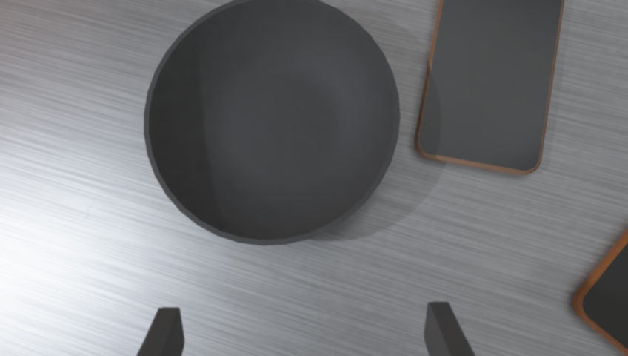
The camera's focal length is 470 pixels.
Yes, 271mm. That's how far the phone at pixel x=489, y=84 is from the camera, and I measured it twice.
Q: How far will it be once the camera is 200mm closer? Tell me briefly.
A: That comes to 71mm.
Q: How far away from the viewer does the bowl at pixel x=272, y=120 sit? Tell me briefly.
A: That's 283mm.
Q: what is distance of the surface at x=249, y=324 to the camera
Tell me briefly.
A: The camera is 271mm from the surface at x=249, y=324.
